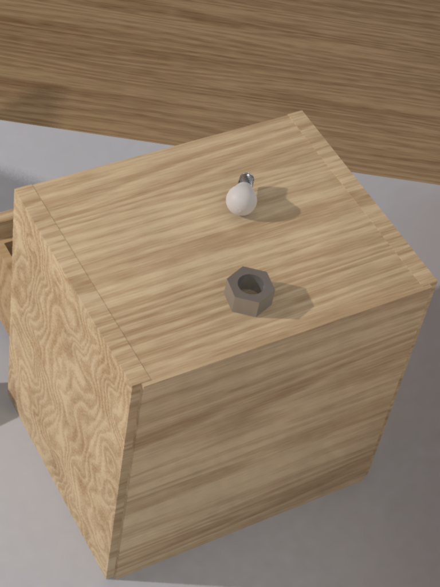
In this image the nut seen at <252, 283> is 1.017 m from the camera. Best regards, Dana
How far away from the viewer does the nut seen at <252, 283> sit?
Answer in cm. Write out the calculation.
Depth = 101.7 cm (your figure)
There's nothing to calculate: the depth is 101.7 cm.
